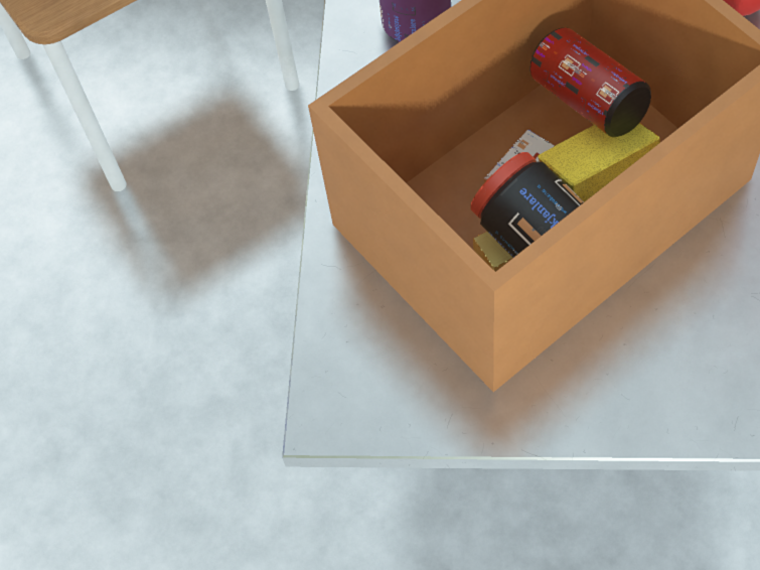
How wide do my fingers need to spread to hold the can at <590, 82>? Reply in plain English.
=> roughly 0.06 m
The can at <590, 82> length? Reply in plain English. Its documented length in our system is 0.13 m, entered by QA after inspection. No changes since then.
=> It's 0.13 m long.
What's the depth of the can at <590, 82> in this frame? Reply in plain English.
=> That's 1.27 m.
